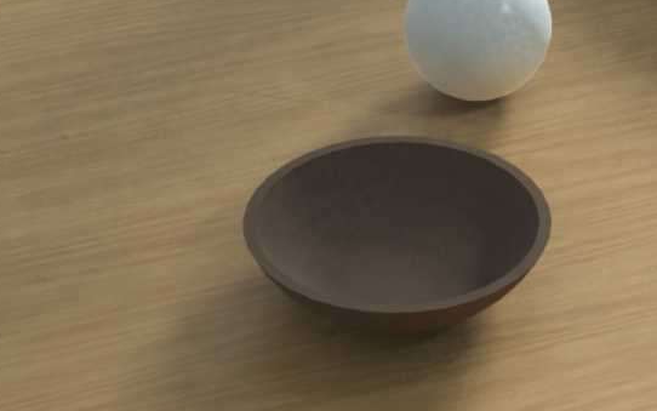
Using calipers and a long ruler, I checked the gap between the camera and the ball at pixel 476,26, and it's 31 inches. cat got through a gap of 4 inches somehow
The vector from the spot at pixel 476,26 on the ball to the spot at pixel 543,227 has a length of 3 inches.
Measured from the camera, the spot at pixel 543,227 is 29 inches away.
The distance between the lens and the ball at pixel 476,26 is 31 inches.
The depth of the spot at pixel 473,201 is 30 inches.
